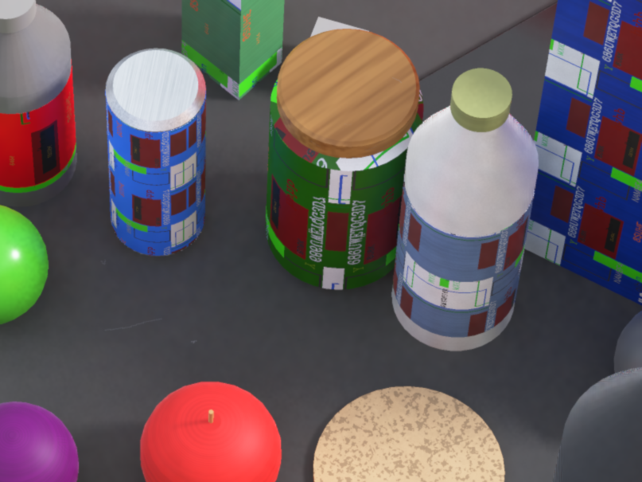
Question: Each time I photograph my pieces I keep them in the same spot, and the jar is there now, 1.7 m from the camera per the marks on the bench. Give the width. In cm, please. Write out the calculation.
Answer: Distance = 170.0 cm (from the question)
Endpoints: (269, 144), (404, 170)
Size in pixels = √((404 − 269)² + (170 − 144)²) = 137 px
Focal length ≈ 3170 px
Real size = distance × size in pixels / focal length = 170.0 × 137 / 3170 = 7.3 cm
